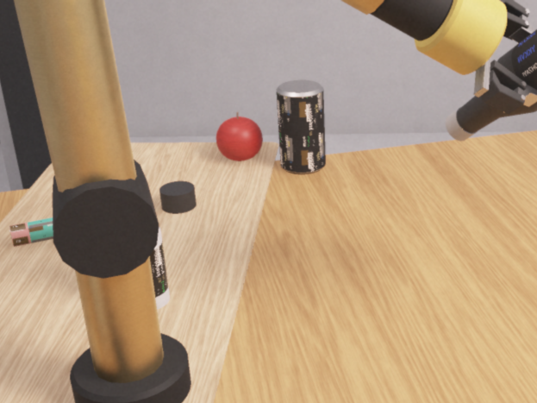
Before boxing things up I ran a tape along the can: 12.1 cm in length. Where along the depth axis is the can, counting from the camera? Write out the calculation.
Actual size ≈ 12.1 cm, as given
Opposite edges: (299, 80), (302, 173)
Size in the image = √((302 − 299)² + (173 − 80)²) = 93 px
Focal length ≈ 820 px
Depth = focal length × actual size / size in the image = 820 × 12.1 / 93 = 106.7 cm
